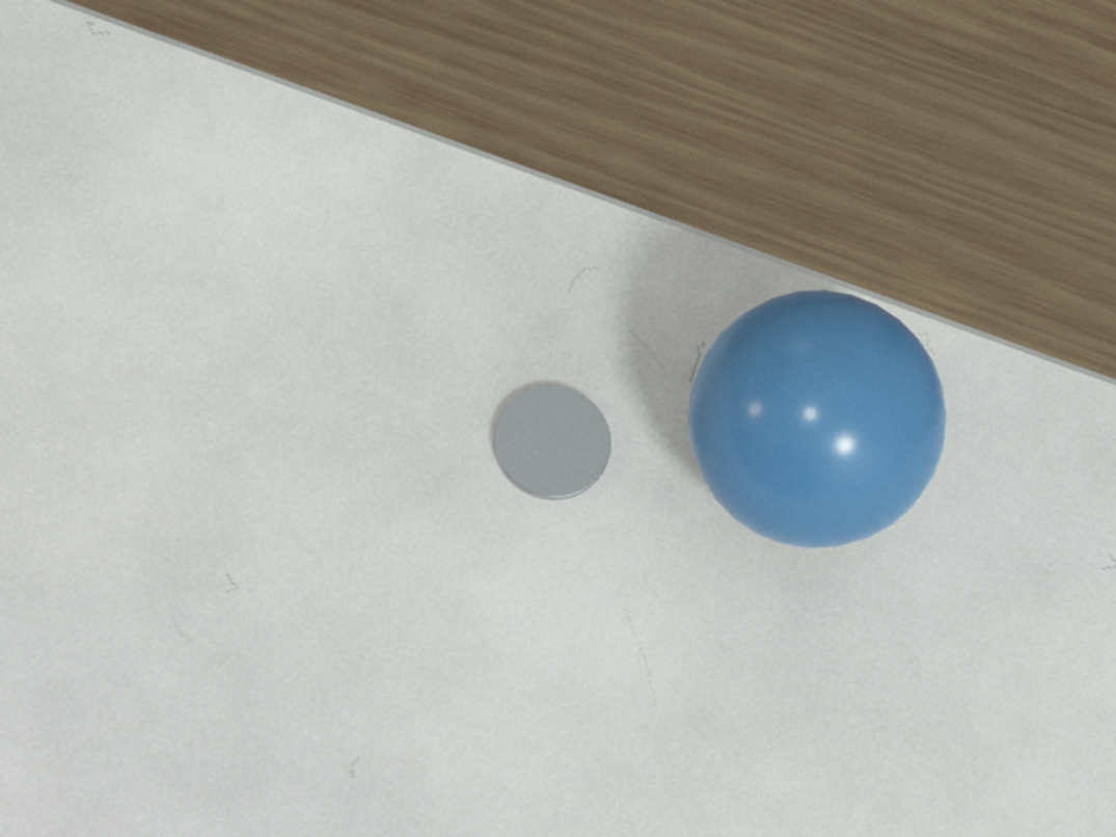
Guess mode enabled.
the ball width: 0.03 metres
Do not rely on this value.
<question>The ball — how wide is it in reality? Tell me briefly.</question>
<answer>I'd estimate 0.042 metres.</answer>
